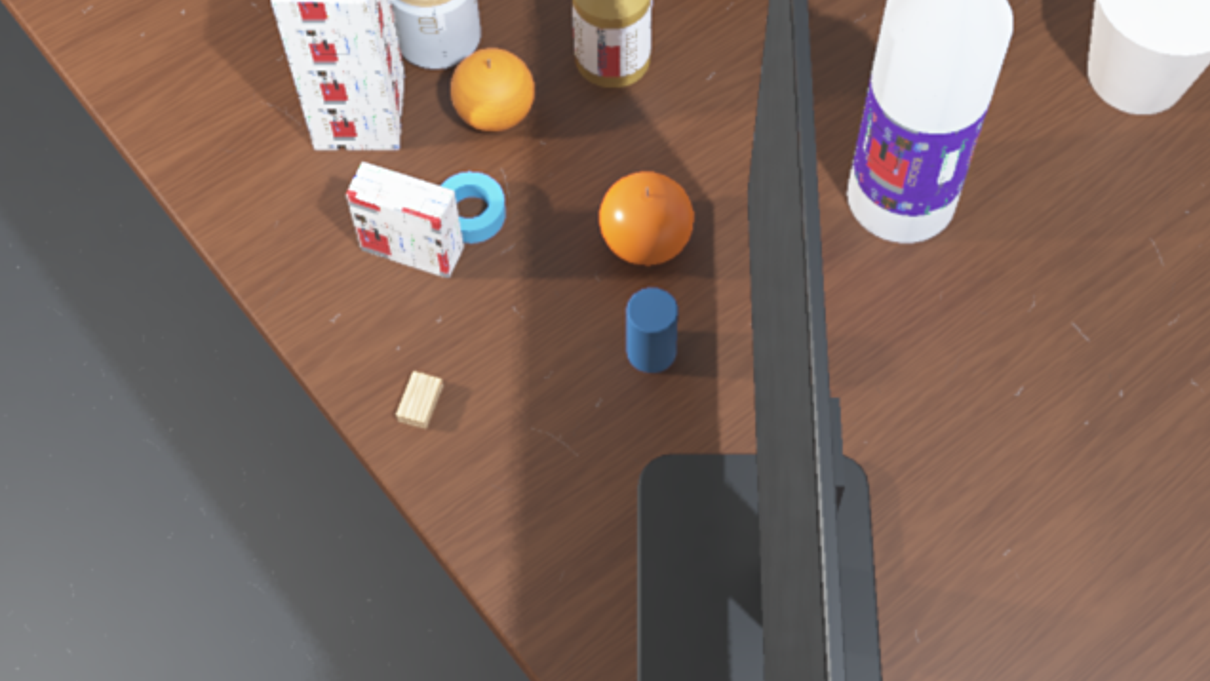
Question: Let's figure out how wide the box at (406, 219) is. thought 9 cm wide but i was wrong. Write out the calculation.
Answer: Depth ≈ 128.6 cm
Opposite edges: (348, 201), (460, 237)
Size in the image = √((460 − 348)² + (237 − 201)²) = 118 px
Focal length ≈ 1710 px
Physical size = depth × size in the image / focal length = 128.6 × 118 / 1710 = 8.9 cm
